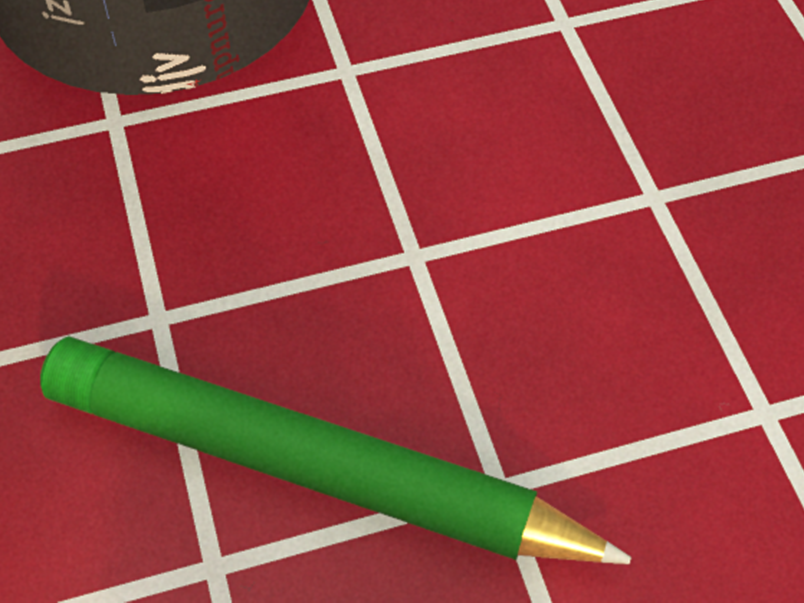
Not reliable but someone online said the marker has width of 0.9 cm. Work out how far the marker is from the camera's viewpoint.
about 21.3 cm
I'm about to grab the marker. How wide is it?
about 1.2 cm
